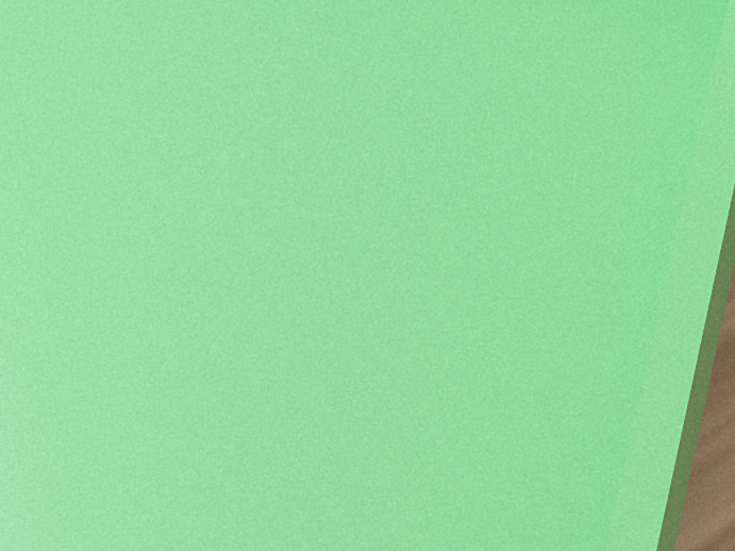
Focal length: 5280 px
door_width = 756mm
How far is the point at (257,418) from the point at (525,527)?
51mm

